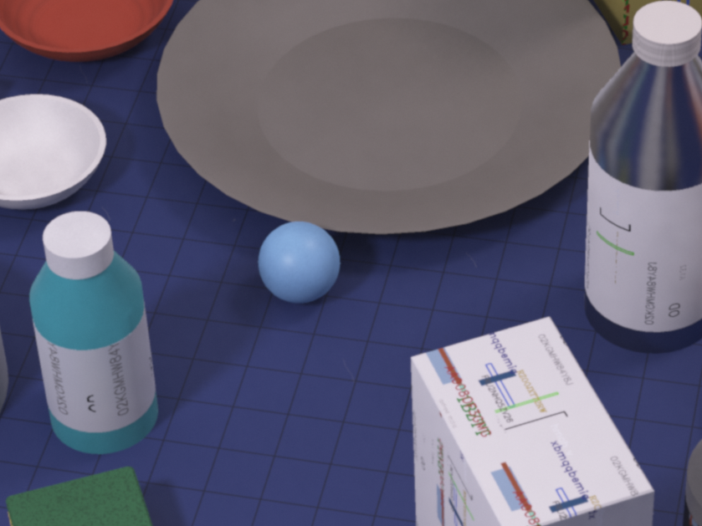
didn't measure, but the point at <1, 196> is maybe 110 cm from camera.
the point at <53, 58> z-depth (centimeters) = 140.7
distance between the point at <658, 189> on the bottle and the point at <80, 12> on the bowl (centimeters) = 41
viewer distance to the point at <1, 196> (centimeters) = 131.3
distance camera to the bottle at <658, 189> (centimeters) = 117.7
